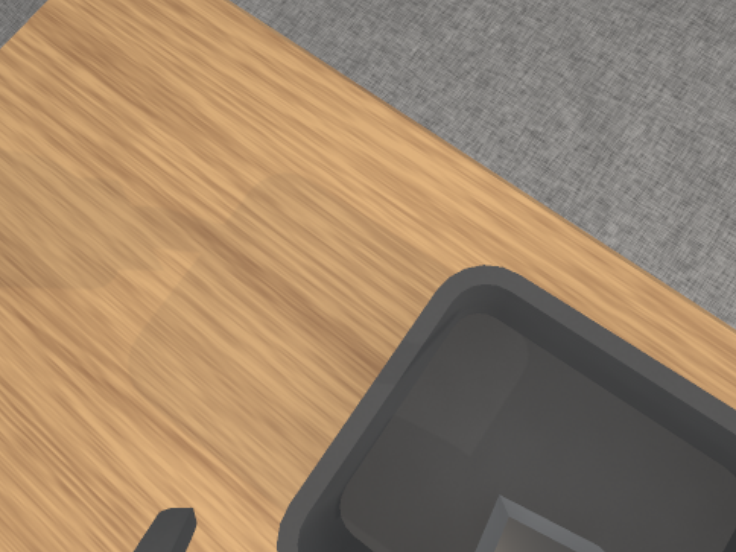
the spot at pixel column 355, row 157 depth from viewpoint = 16.8 centimetres
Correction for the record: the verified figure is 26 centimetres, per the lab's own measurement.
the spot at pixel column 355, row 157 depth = 26 centimetres
